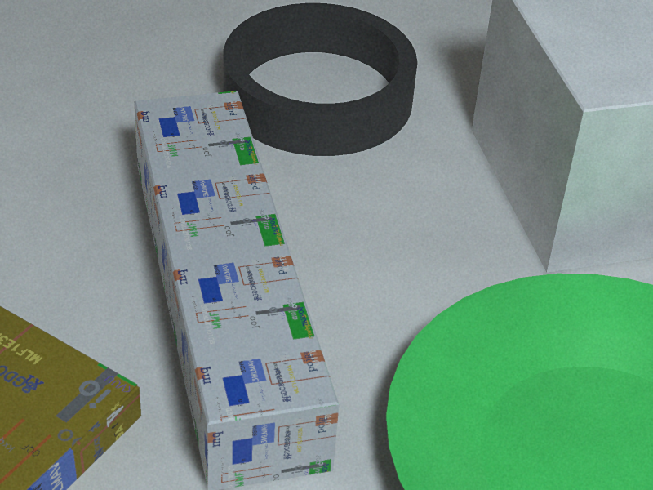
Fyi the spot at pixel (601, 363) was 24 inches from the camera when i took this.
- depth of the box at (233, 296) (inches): 23
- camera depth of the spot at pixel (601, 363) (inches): 24
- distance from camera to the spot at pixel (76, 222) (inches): 26
